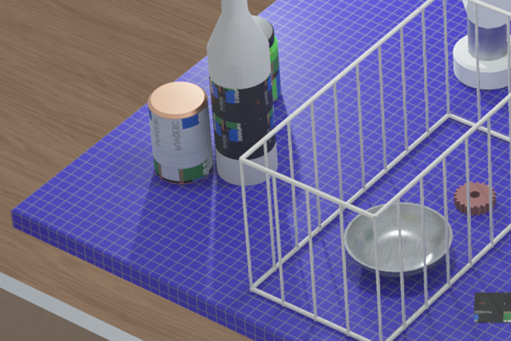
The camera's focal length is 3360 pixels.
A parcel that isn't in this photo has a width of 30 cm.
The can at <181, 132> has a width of 7 cm.
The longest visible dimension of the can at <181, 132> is 13 cm.
